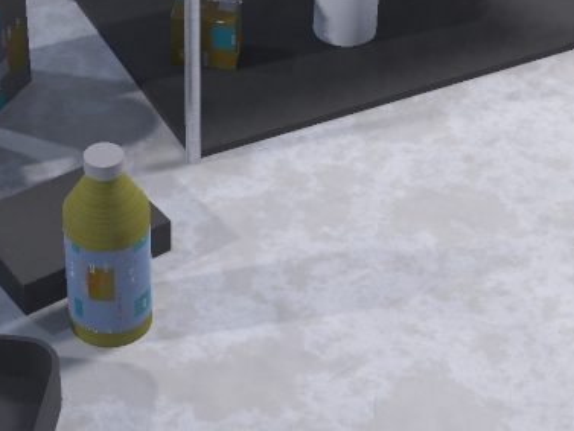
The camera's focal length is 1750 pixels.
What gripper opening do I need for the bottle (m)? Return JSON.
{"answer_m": 0.06}
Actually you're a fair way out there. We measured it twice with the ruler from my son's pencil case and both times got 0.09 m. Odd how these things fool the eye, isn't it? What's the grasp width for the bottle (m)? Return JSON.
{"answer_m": 0.09}
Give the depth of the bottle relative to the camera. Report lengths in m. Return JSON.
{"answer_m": 1.83}
